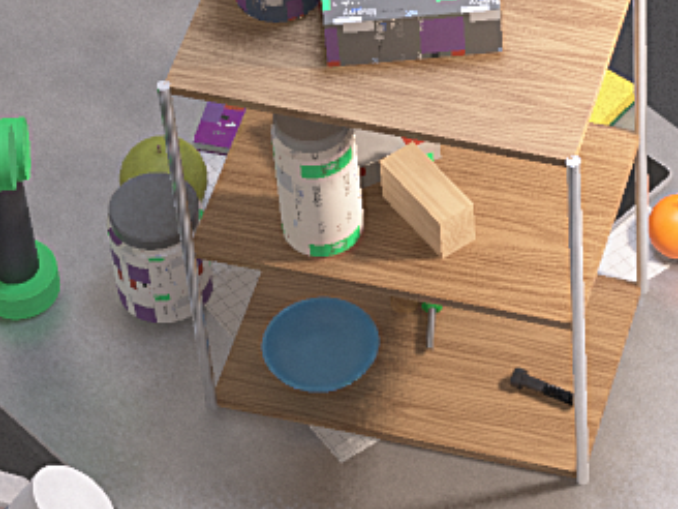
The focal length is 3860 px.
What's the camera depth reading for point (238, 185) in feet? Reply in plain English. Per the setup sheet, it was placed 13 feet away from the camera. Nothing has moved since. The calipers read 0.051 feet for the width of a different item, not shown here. The depth is 13 feet.
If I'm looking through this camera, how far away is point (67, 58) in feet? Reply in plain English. The camera is 14.6 feet from point (67, 58).
